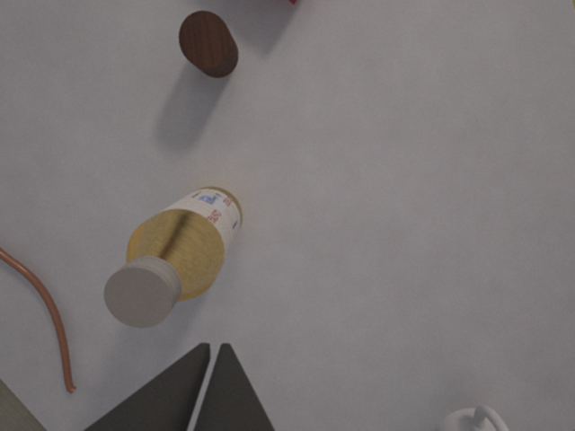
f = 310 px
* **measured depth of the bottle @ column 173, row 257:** 0.152 m.
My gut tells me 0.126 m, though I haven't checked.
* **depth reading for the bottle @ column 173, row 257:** 0.152 m.
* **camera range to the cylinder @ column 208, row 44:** 0.208 m.
